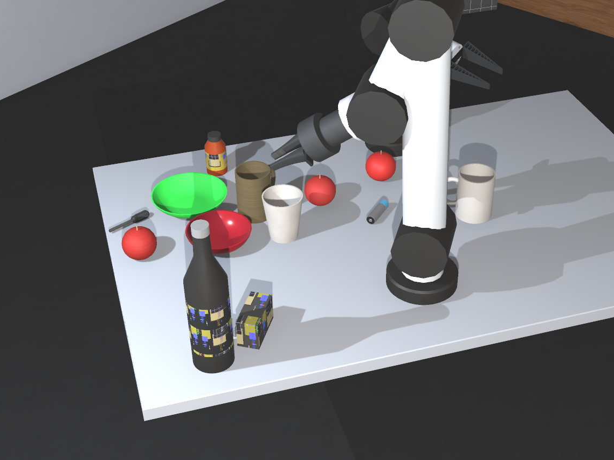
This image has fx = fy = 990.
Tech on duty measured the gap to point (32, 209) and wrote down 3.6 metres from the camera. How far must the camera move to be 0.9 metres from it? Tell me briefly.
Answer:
Going by the figure you gave, it's 2.7 metres.
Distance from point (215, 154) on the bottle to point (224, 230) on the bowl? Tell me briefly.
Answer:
I get 0.2 metres.
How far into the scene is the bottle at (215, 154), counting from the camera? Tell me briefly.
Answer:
The camera is 2.3 metres from the bottle at (215, 154).
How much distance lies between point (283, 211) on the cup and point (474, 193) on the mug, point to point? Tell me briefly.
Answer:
It comes to 0.4 metres.
